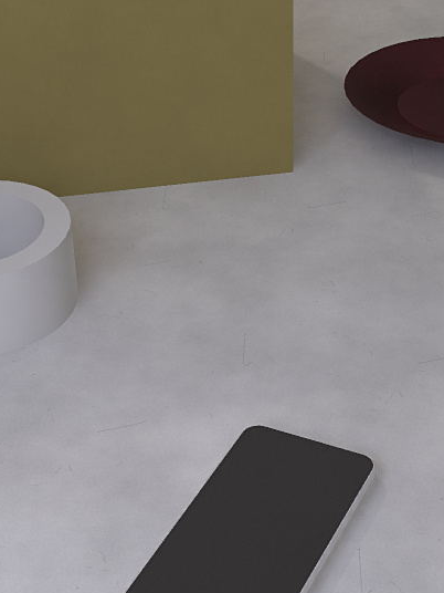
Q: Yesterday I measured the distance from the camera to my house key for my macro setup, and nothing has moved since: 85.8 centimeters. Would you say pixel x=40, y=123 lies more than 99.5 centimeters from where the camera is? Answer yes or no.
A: no
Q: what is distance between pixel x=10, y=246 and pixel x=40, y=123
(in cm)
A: I get 8.8 centimeters.
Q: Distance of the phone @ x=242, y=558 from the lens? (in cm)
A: That's 59.2 centimeters.
